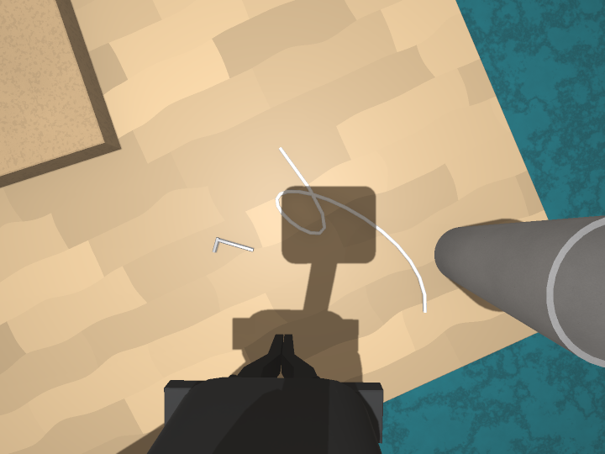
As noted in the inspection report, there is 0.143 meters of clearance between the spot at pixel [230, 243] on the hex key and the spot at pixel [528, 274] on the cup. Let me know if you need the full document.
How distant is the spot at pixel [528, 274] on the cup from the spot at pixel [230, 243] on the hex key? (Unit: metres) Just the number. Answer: 0.143
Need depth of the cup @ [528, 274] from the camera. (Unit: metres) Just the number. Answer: 0.089
